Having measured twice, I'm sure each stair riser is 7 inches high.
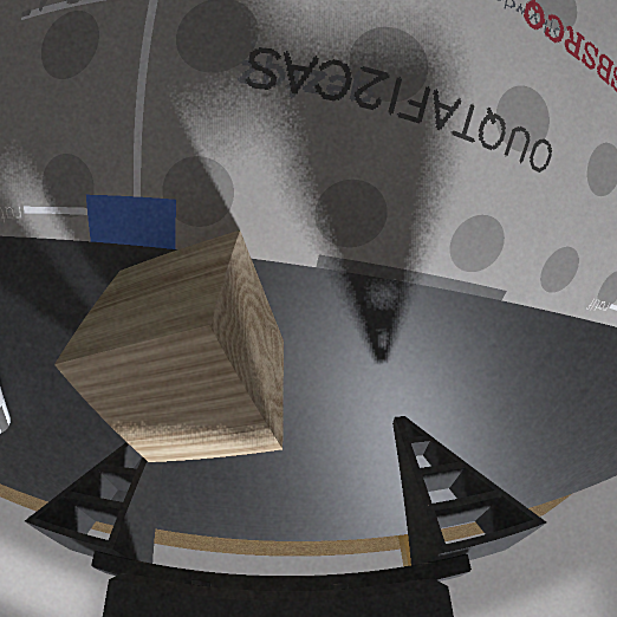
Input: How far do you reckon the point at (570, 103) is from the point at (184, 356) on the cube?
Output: 4.8 inches.
